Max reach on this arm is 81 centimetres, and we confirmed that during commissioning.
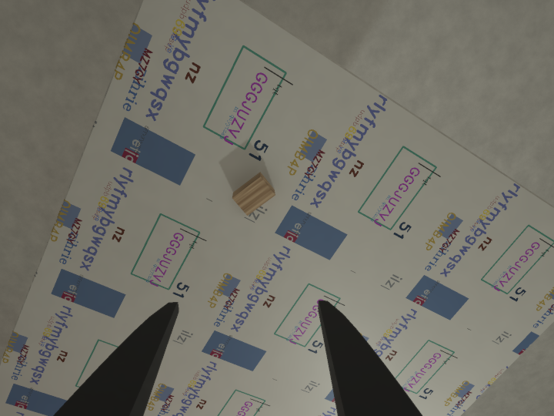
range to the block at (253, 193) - 37.6 centimetres
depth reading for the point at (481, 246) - 44.4 centimetres
